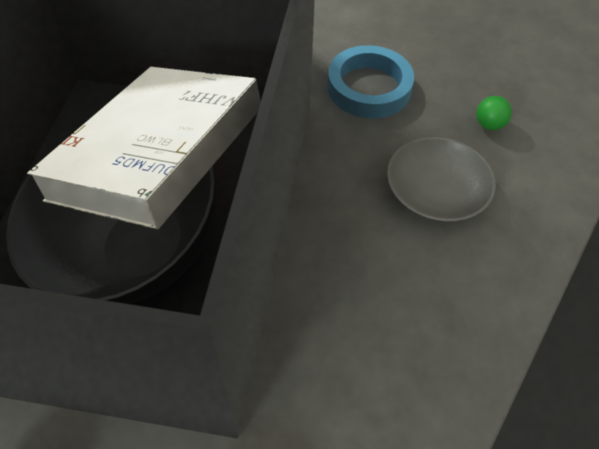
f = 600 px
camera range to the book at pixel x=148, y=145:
0.485 meters
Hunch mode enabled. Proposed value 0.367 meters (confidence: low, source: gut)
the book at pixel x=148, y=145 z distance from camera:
0.485 meters
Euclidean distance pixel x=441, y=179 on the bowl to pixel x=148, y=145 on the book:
0.333 meters
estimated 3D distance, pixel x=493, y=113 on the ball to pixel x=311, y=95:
0.217 meters
